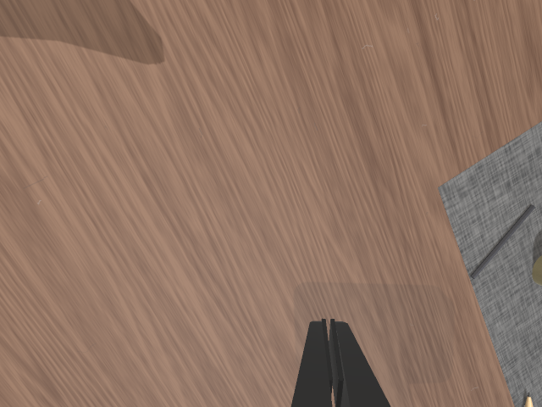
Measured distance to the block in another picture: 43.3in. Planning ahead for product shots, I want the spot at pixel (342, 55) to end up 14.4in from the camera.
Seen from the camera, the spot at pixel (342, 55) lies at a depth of 8.8in.
